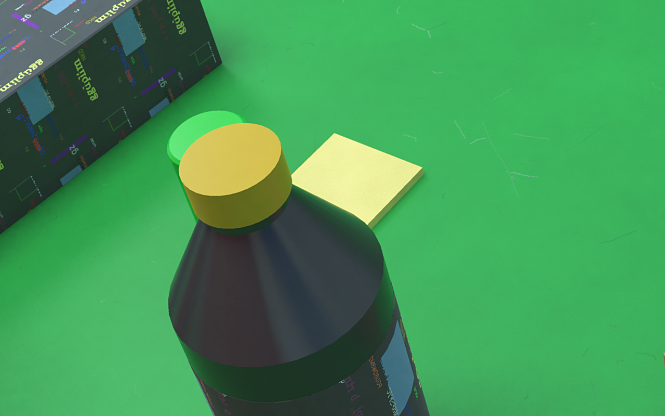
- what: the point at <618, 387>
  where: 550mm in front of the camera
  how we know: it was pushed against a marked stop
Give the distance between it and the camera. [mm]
550mm

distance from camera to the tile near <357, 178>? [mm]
665mm

